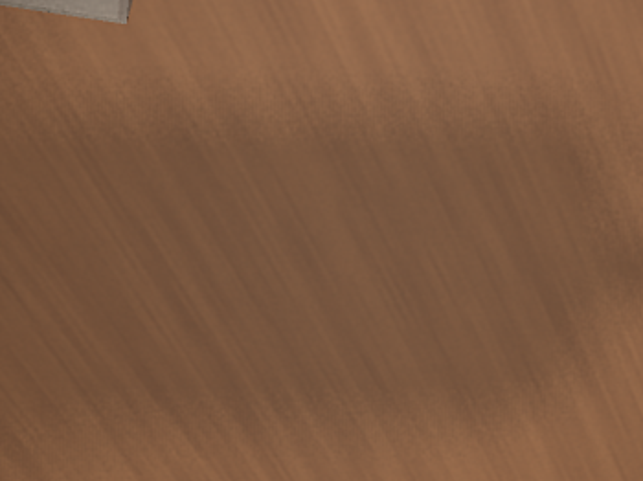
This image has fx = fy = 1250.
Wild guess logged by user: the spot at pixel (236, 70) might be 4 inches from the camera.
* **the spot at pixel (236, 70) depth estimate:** 5.3 inches
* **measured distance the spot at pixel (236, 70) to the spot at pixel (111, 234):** 1 inch
